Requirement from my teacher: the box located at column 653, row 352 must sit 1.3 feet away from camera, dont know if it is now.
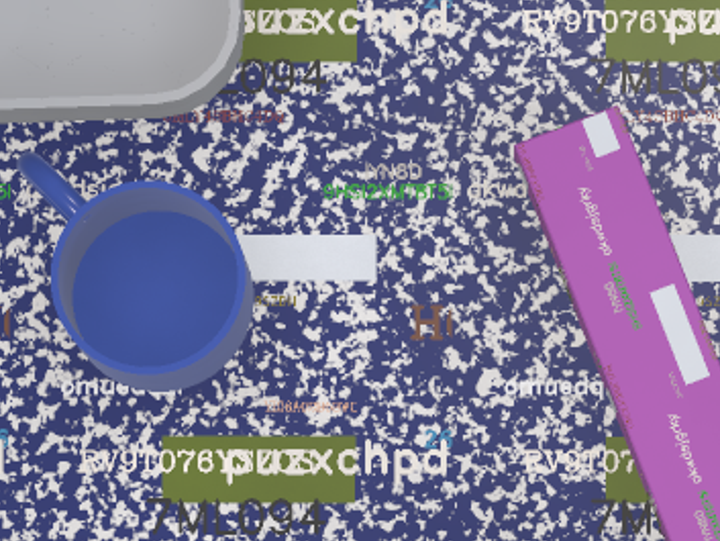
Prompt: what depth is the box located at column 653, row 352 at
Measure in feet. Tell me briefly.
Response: The box located at column 653, row 352 sits 7.2 feet from the camera.

